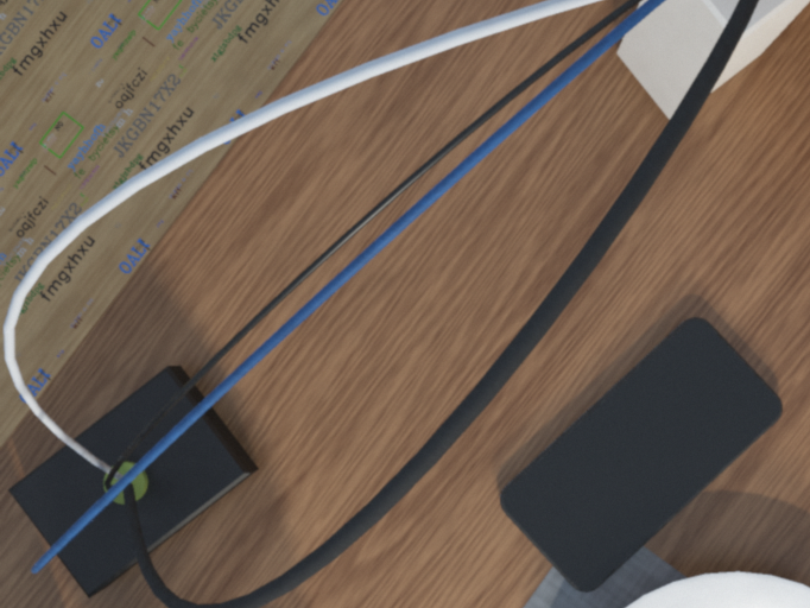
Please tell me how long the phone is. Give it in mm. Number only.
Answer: 158
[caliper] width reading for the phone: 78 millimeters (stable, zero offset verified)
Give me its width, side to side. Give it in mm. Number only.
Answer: 78
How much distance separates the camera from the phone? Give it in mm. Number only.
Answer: 564
